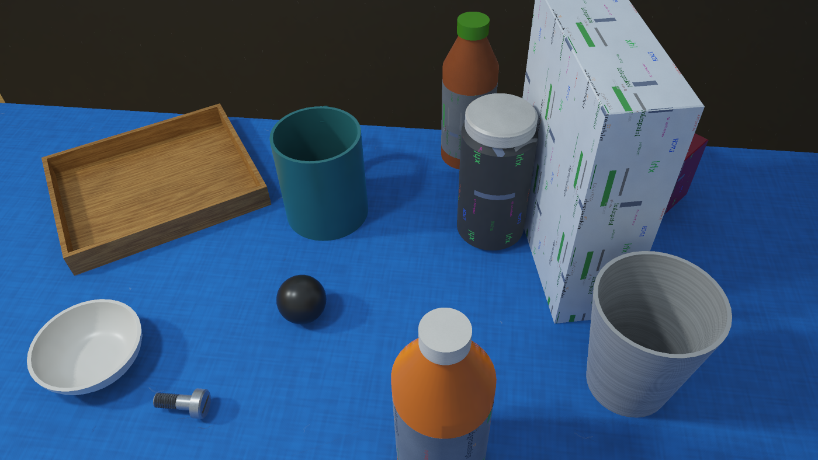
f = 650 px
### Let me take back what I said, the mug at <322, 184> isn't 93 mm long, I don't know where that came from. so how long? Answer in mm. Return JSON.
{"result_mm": 129}

